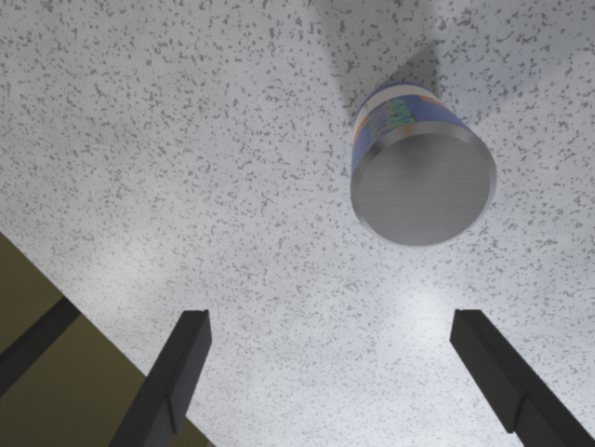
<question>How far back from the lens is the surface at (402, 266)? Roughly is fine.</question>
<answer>32 centimetres</answer>
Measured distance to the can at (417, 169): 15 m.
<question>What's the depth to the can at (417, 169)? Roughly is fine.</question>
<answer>Roughly 15 centimetres. The 15 m figure must have the wrong number or unit.</answer>
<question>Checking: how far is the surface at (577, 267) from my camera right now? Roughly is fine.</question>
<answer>29 centimetres</answer>
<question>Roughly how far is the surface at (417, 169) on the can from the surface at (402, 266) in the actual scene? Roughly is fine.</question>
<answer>19 centimetres</answer>
